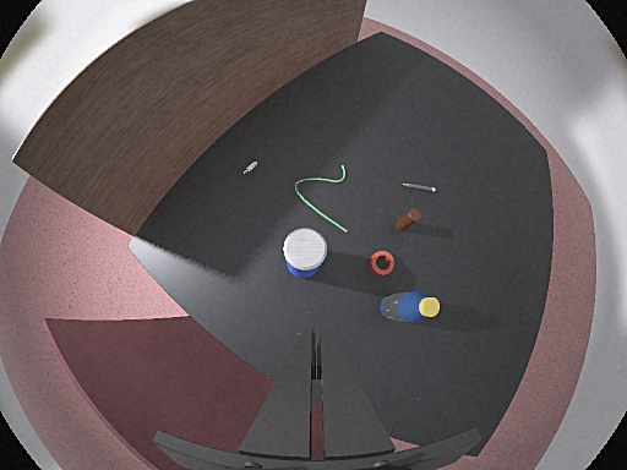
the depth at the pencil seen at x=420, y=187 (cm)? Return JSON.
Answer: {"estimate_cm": 51.7}
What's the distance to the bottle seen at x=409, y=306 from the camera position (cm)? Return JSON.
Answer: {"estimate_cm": 32.1}
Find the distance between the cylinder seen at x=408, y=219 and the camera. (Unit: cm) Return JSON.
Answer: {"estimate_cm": 43}
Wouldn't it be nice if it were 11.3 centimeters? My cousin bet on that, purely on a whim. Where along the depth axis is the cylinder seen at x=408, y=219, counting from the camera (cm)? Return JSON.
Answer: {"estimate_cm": 43}
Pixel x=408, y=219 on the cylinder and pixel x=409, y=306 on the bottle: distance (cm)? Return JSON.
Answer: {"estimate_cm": 18.6}
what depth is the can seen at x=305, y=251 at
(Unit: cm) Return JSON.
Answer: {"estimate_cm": 33.3}
